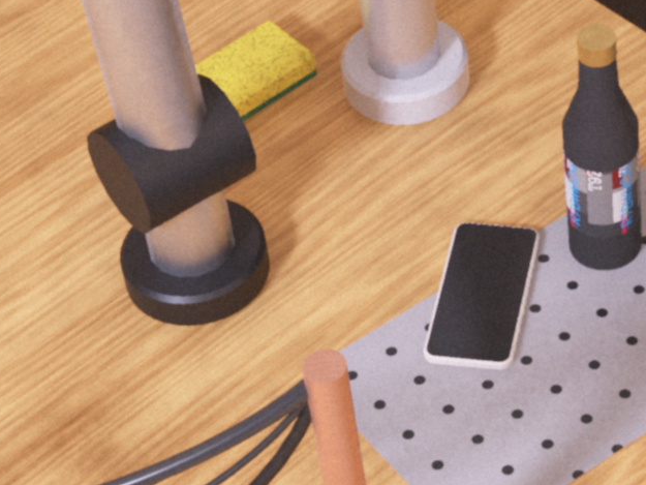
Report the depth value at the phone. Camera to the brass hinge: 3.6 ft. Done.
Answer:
Seen from the camera, the phone lies at a depth of 6.6 ft.
